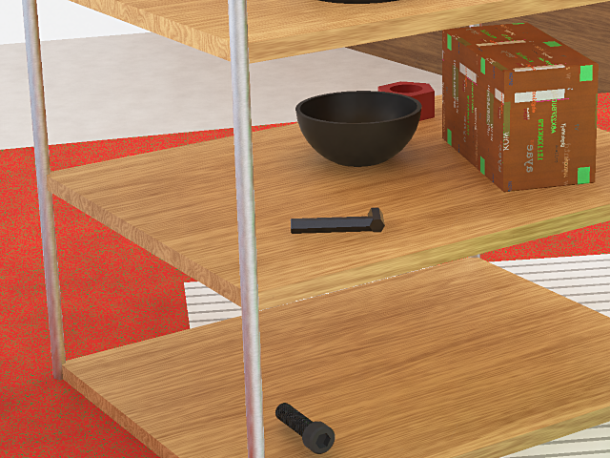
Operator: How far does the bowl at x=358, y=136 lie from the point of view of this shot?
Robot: 1132 millimetres
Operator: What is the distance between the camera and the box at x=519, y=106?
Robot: 1085 millimetres
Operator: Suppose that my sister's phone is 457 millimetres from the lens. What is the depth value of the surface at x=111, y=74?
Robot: 5095 millimetres
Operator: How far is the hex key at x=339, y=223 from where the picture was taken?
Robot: 1035 millimetres
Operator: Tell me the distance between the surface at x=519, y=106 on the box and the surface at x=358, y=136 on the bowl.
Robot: 112 millimetres
